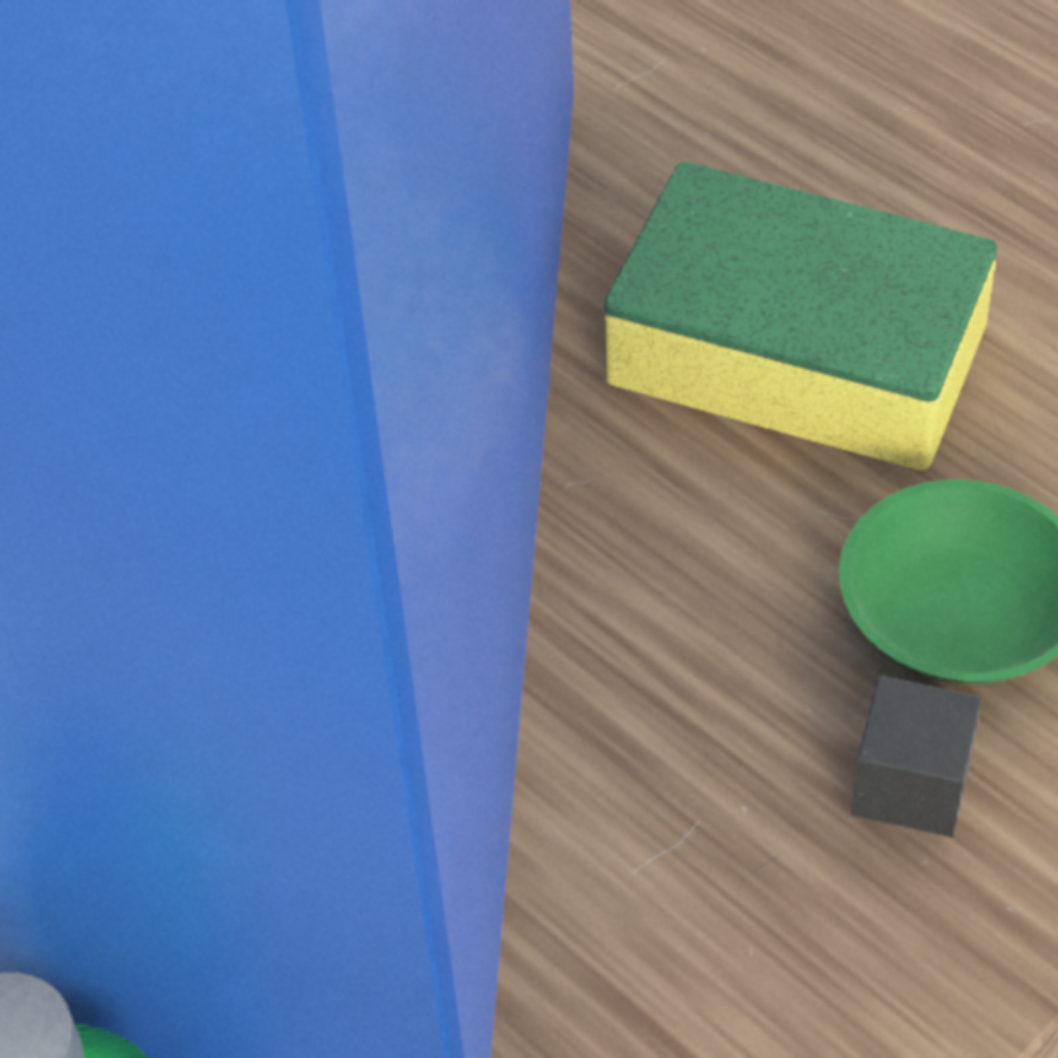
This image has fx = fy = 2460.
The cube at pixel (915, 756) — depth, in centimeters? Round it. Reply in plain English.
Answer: The distance between the lens and the cube at pixel (915, 756) is 70 centimetres.
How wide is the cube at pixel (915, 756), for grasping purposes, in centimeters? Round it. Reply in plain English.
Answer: The physical width of the cube at pixel (915, 756) comes out to 3 centimetres.
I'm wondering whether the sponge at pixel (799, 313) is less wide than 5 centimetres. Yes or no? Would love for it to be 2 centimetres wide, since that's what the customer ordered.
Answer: No.
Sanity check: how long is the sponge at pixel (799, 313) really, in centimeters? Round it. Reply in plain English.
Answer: The longest visible dimension of the sponge at pixel (799, 313) is 12 centimetres.
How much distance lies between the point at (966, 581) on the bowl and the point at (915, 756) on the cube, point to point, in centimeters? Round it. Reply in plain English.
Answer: The segment joining the point at (966, 581) on the bowl and the point at (915, 756) on the cube has a length of 9 centimetres.
